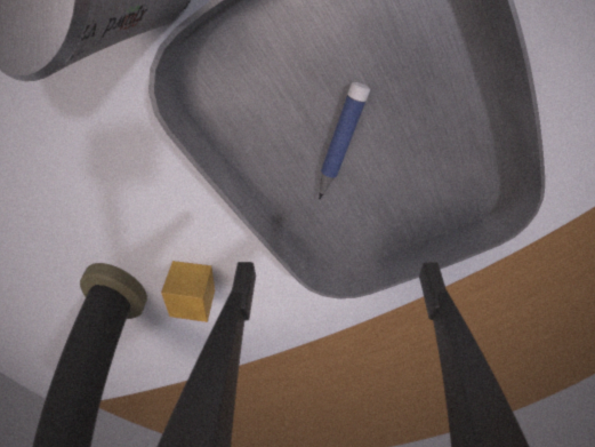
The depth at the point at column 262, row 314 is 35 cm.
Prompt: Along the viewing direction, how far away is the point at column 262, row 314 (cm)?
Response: 35 cm

